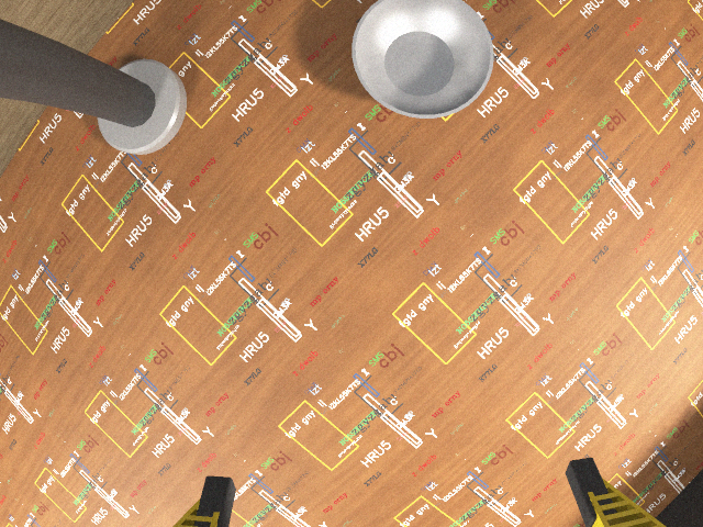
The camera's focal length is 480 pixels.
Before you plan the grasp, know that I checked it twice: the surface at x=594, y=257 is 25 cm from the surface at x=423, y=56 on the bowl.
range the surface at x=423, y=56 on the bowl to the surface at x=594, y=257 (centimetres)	25
